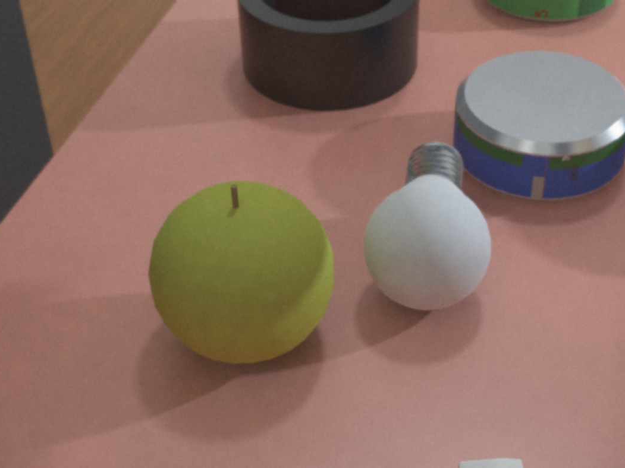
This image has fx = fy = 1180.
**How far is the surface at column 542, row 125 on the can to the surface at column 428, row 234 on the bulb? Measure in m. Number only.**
0.109

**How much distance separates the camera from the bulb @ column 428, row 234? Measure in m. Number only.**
0.473

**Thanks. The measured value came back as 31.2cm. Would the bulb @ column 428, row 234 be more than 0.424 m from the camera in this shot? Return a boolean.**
false

